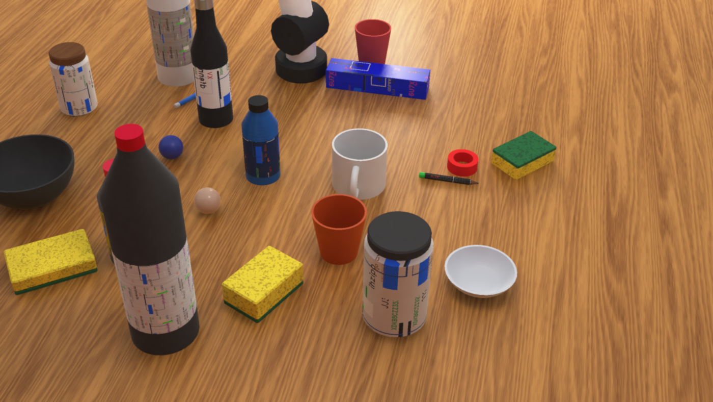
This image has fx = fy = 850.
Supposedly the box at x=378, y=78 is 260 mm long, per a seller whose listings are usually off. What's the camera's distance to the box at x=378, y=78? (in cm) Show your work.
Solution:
True size ≈ 18.9 cm
Endpoints: (326, 72), (429, 84)
Apparent size = √((429 - 326)² + (84 - 72)²) = 104 px
Distance from the camera = focal length × true size / apparent size = 850 × 18.9 / 104 = 154.5 cm
